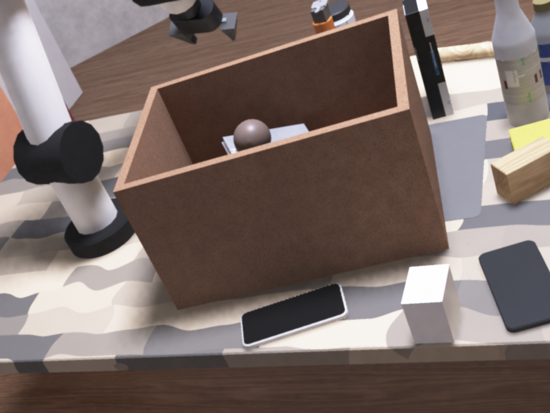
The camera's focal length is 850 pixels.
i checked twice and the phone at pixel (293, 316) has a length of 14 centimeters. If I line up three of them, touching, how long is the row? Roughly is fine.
It works out to 42 centimeters.
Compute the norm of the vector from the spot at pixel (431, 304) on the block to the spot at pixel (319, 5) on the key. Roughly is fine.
Straight line: 65 centimeters.
